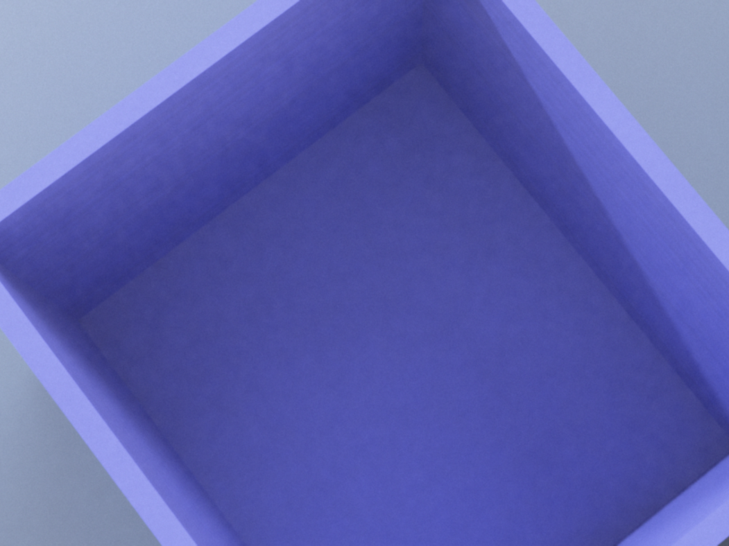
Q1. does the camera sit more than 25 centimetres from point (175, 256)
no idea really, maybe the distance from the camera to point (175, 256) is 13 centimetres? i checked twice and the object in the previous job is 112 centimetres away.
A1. yep

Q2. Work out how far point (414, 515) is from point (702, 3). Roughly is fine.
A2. 13 centimetres

